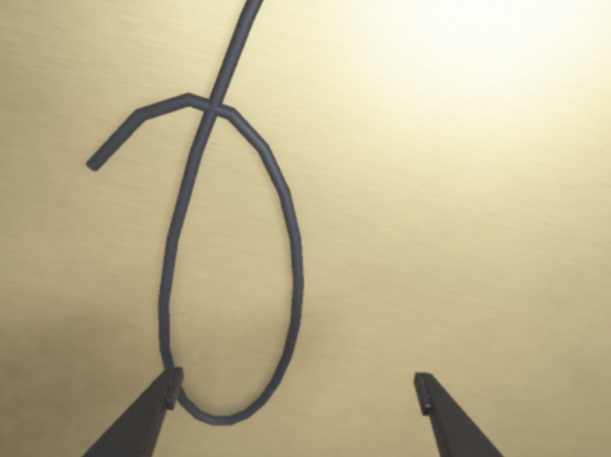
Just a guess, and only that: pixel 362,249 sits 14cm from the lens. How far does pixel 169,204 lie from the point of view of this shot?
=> Roughly 21cm
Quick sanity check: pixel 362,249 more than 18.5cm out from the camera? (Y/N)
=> Y
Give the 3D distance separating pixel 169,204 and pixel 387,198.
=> Roughly 10.4cm
